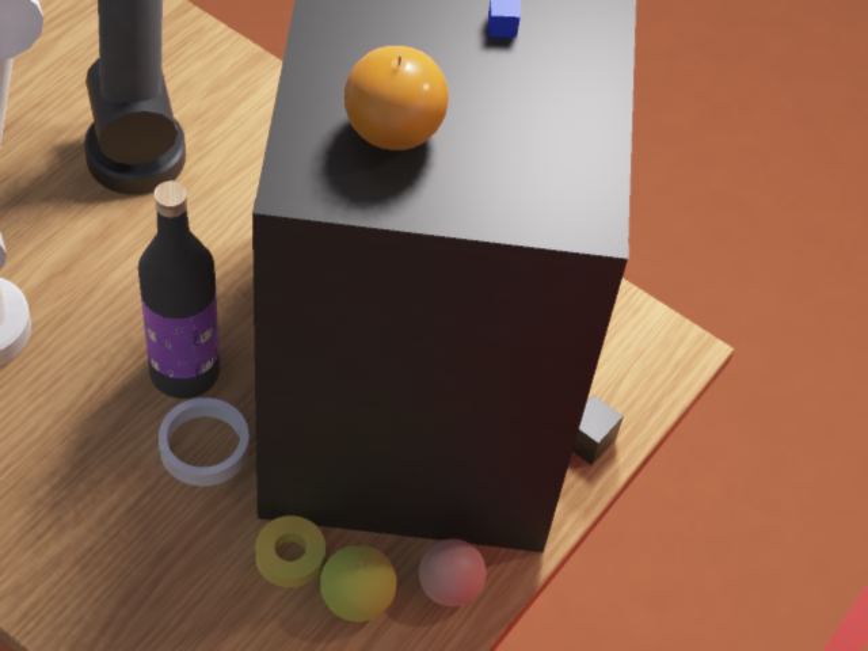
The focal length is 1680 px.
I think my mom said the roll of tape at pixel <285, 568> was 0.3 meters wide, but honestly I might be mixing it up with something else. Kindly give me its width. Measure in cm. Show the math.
Depth ≈ 168.6 cm
Edge pixels: (255, 551), (324, 551)
Size in the image = 324 - 255 = 69 px
Actual size = depth × size in the image / focal length = 168.6 × 69 / 1680 = 6.9 cm
